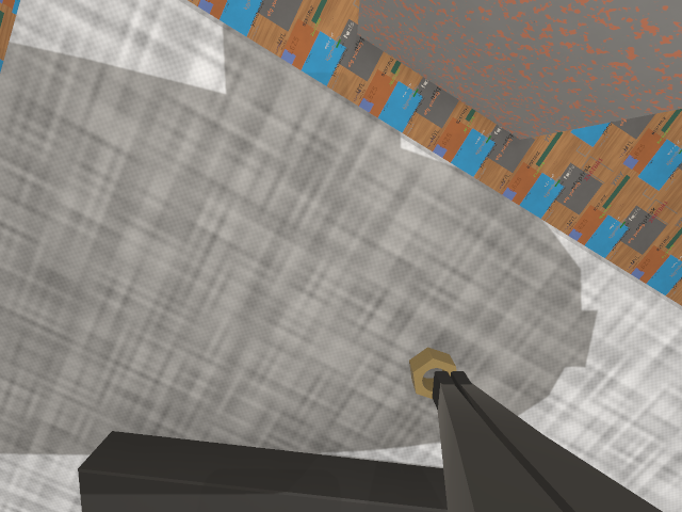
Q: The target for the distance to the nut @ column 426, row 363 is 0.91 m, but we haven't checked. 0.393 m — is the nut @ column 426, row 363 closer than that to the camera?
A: Yes
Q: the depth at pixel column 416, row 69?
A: The camera is 0.858 m from pixel column 416, row 69.
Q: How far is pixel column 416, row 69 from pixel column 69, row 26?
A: approx 0.886 m
